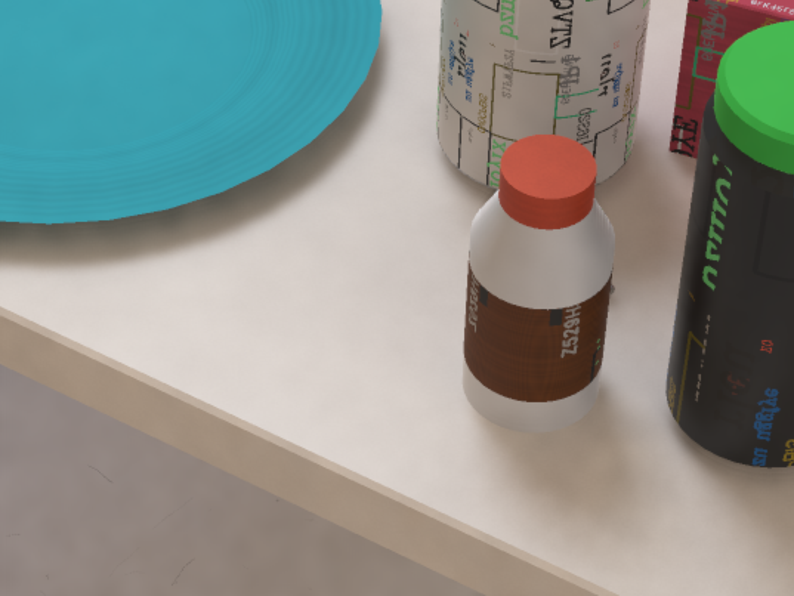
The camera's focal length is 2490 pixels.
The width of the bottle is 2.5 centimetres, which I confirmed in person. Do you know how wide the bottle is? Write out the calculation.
Physical span = 2.5 cm, as given
Answer: 2.5 cm
